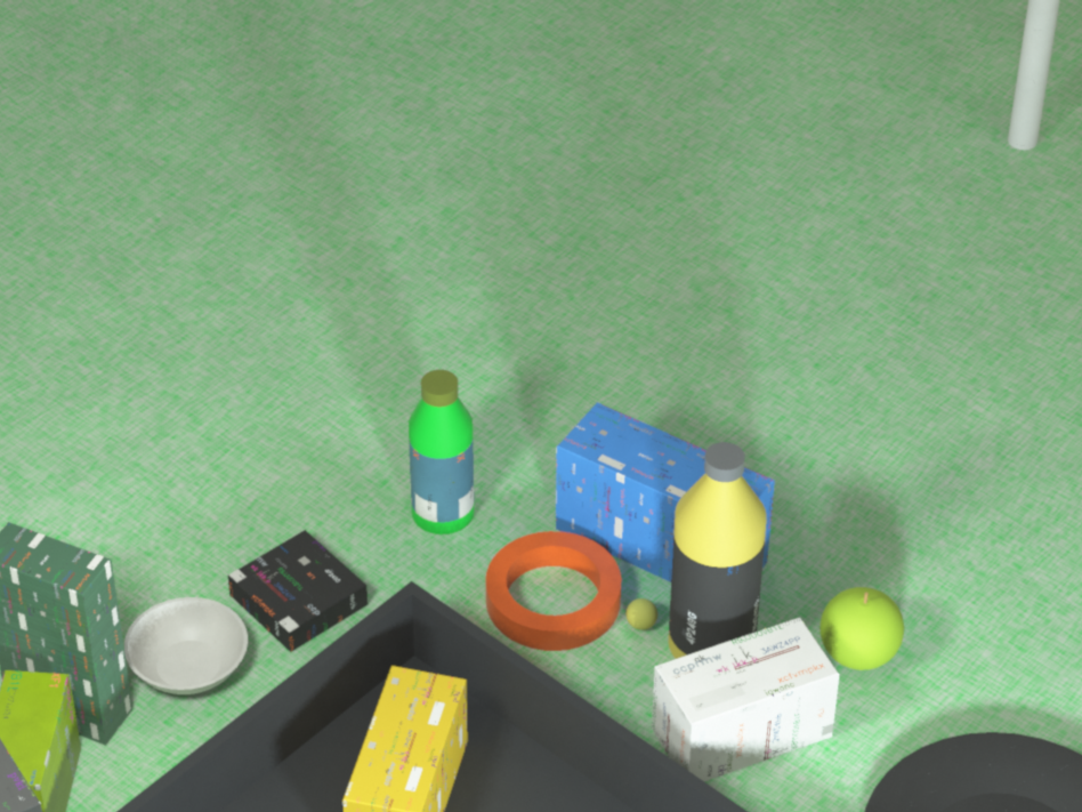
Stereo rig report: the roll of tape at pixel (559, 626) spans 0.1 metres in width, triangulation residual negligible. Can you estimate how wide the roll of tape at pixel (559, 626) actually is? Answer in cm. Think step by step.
Physical size = 10.0 cm (your figure)
There's nothing to calculate: the width is 10.0 cm.
